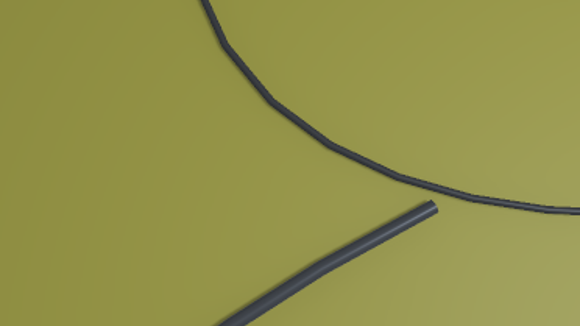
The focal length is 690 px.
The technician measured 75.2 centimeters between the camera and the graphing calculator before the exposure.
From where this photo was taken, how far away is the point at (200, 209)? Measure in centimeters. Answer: 27.8
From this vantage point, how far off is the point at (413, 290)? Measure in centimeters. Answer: 27.2
